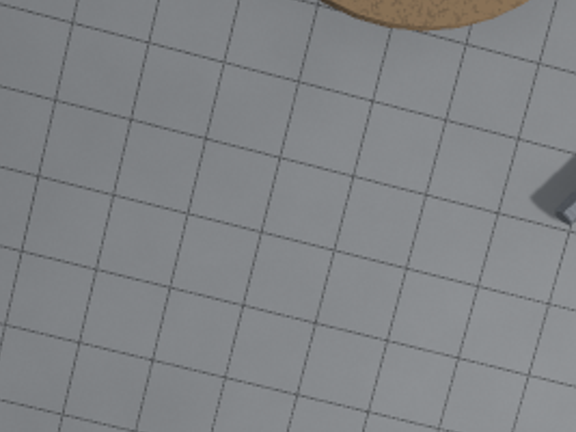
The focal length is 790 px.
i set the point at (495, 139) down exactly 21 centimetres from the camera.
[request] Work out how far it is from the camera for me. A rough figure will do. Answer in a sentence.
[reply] The distance between the lens and the point at (495, 139) is 21 centimetres.
